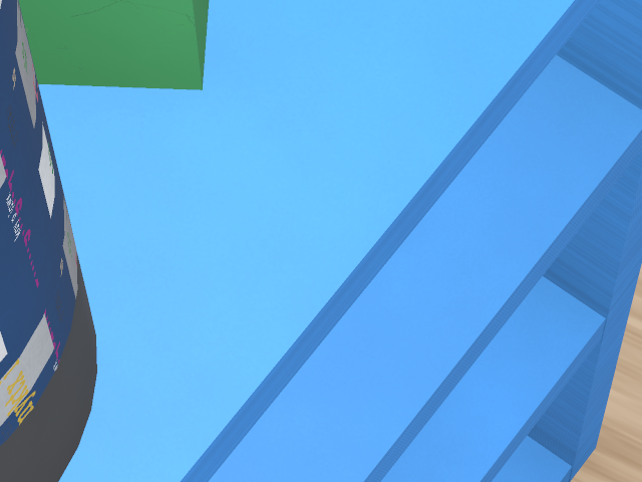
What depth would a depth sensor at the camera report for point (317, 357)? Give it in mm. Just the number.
641
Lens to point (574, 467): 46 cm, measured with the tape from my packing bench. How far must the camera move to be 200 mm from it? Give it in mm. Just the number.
260
